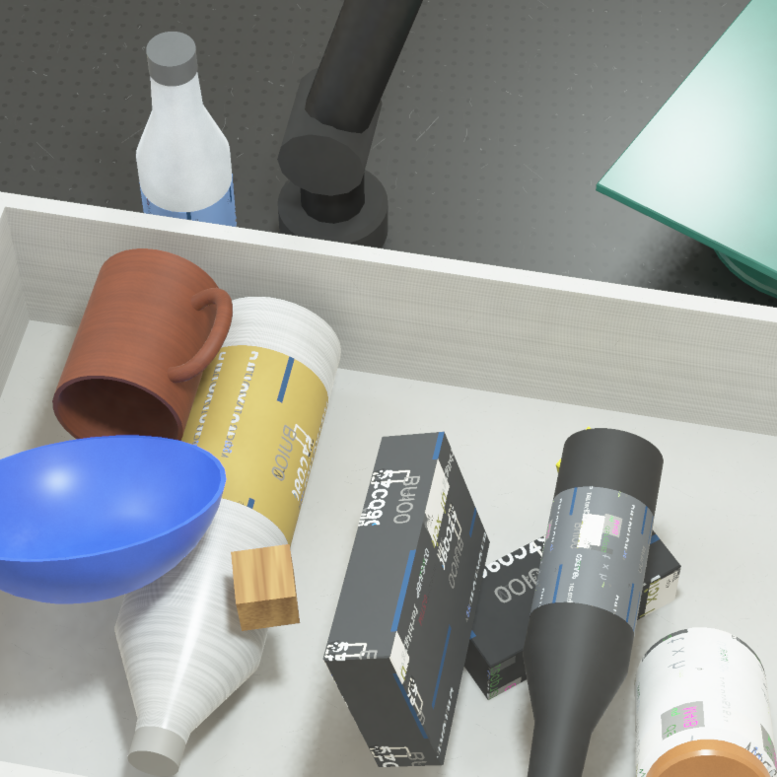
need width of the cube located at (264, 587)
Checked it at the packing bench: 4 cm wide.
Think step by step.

Physical size = 4.0 cm (as stated)
No estimate is needed, so the answer is 4.0 cm.
